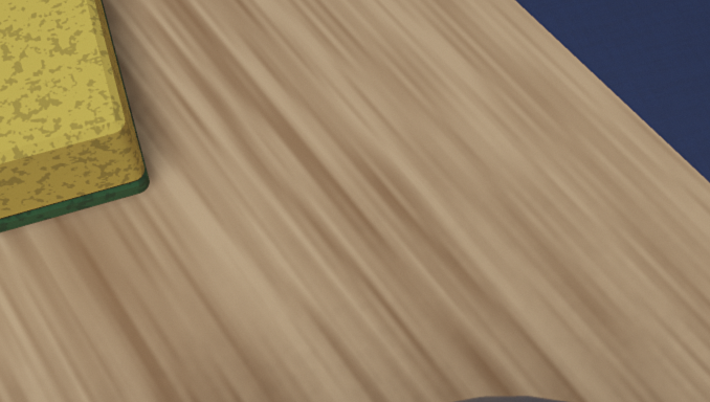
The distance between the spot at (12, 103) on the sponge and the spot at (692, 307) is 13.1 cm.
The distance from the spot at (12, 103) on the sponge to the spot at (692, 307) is 13.1 cm.
